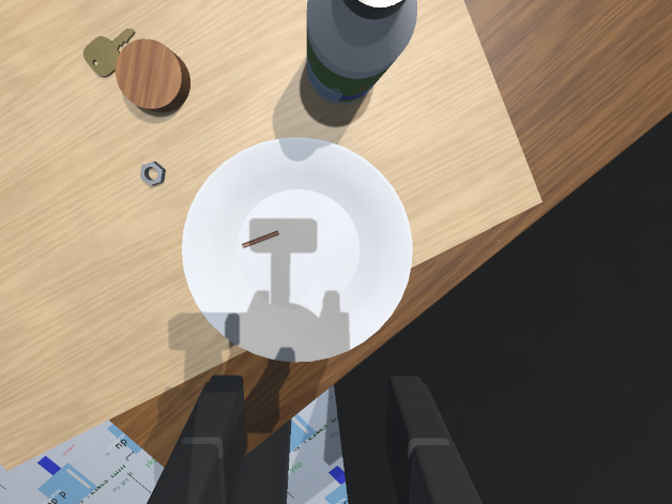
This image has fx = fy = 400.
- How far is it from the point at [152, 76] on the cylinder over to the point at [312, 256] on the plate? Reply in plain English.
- Around 0.177 metres.
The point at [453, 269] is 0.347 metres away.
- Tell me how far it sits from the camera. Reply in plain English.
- That's 0.347 metres.
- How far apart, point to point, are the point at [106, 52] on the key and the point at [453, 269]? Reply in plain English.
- 0.321 metres
